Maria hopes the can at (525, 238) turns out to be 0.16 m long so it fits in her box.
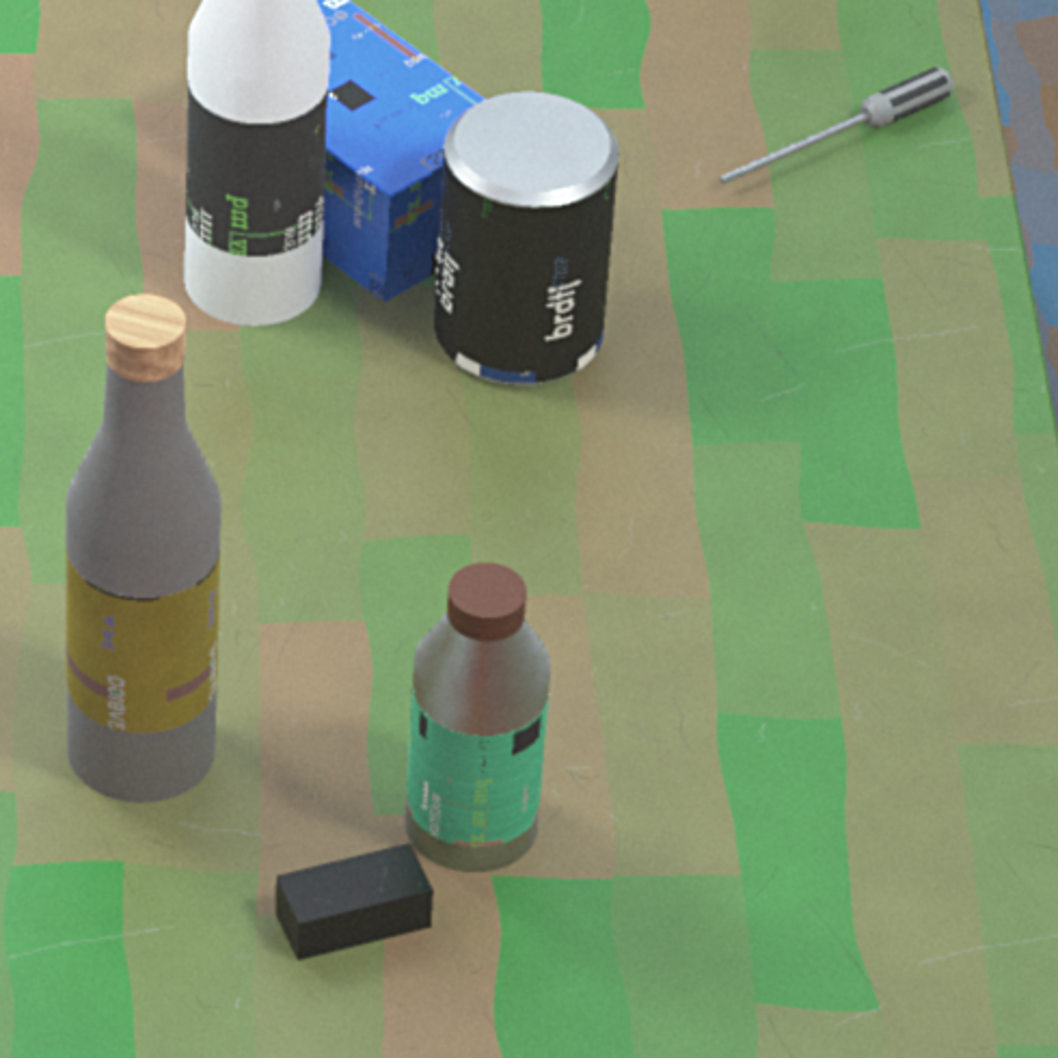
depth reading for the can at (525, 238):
2.29 m
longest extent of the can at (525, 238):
0.13 m
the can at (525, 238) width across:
0.07 m
